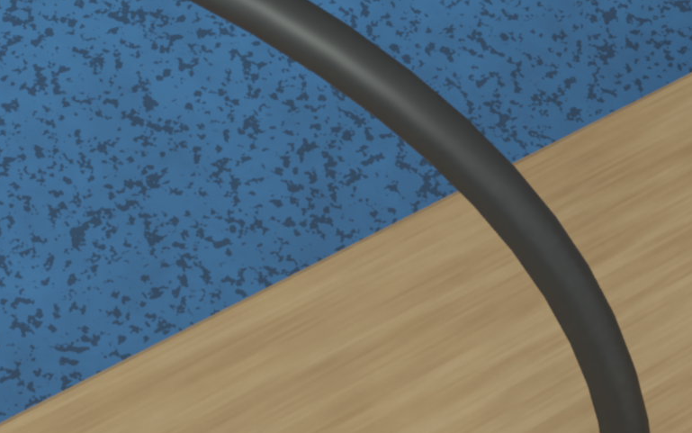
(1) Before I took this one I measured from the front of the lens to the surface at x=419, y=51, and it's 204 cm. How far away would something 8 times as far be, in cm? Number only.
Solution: 1632
